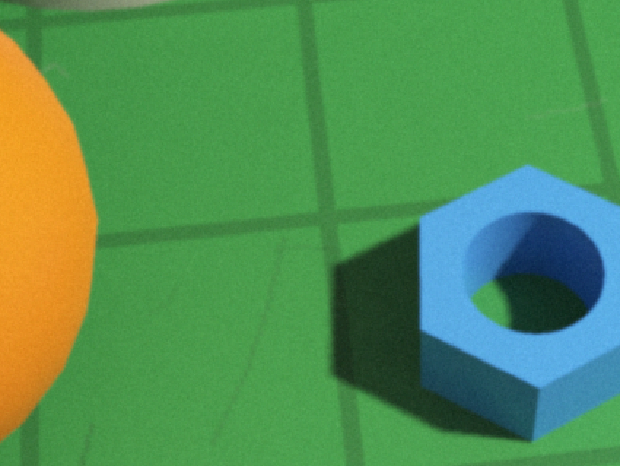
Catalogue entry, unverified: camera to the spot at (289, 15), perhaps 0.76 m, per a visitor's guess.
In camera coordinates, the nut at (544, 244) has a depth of 0.24 m.
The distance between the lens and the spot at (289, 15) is 0.28 m.
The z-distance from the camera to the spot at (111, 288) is 0.25 m.
